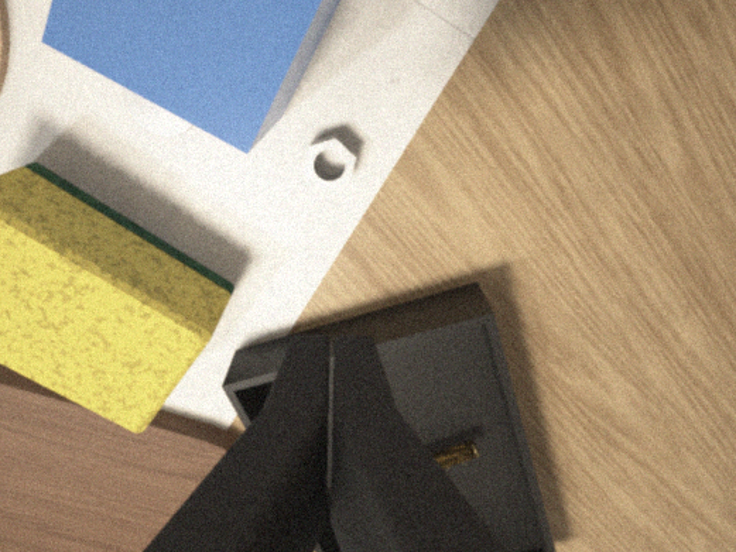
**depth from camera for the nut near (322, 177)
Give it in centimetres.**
15.9 cm

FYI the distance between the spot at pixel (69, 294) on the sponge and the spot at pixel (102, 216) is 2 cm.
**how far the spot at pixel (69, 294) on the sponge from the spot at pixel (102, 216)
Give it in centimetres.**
2 cm

